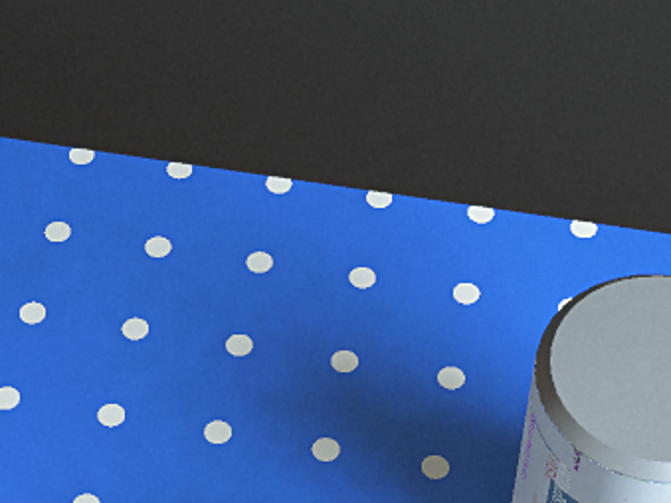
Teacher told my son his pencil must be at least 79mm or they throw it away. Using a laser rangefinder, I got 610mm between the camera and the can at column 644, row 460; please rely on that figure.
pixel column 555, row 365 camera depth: 628mm.
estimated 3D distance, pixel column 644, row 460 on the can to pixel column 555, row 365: 37mm.
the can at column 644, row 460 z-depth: 610mm.
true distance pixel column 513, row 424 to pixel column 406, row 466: 38mm.
